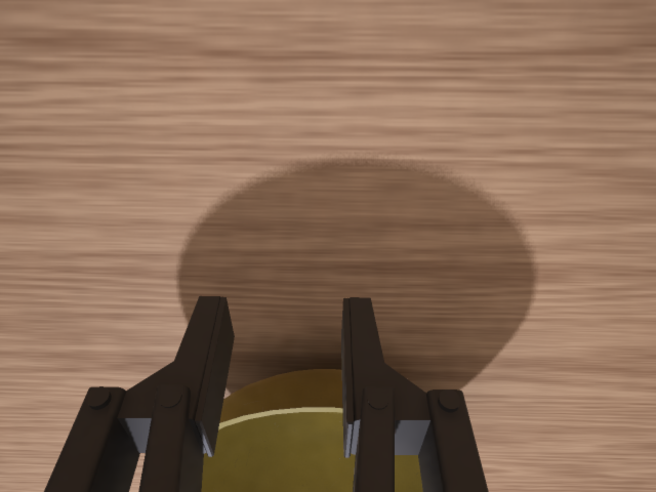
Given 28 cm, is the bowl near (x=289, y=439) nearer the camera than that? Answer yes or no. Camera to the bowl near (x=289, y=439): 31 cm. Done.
No.
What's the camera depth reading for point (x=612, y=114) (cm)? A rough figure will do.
16 cm.
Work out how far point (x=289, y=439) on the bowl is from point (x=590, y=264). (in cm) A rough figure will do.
21 cm.
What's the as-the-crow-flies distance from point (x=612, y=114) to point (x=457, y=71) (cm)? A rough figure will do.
6 cm.
